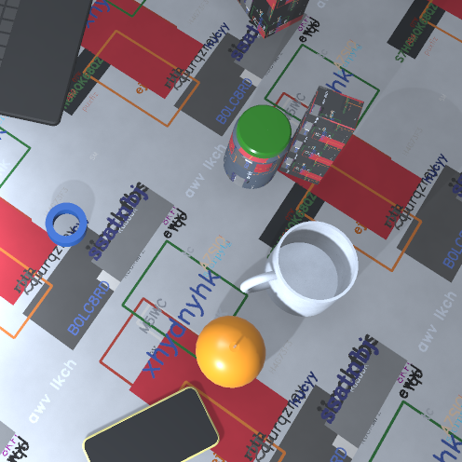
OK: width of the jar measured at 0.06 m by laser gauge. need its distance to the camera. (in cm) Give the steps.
Real size = 6.0 cm (given)
Edges: (232, 134), (281, 158)
Apparent size = √((281 - 232)² + (158 - 134)²) = 55 px
Focal length ≈ 930 px
Depth = focal length × real size / apparent size = 930 × 6.0 / 55 = 101.5 cm
